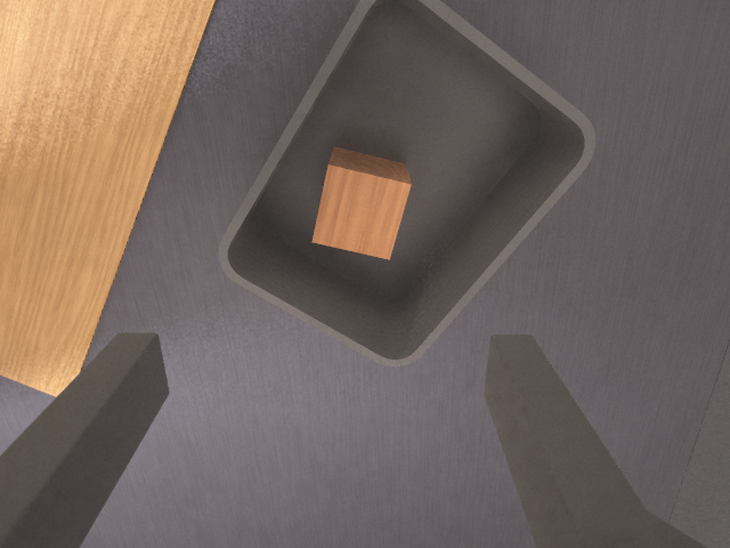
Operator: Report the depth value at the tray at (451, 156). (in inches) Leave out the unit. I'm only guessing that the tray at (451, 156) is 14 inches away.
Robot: 8
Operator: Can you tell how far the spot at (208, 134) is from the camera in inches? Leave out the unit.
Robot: 8
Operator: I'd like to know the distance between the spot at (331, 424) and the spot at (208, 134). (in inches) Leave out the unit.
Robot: 7
